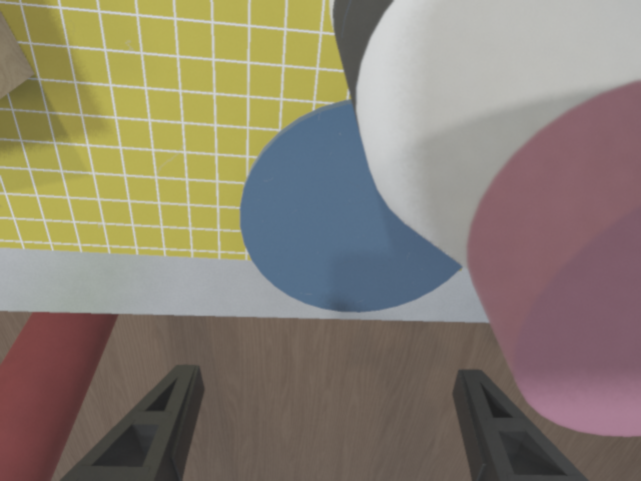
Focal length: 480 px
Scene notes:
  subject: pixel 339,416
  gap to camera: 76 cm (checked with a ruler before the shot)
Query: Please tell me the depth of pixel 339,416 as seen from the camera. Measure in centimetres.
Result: It's 76 cm.
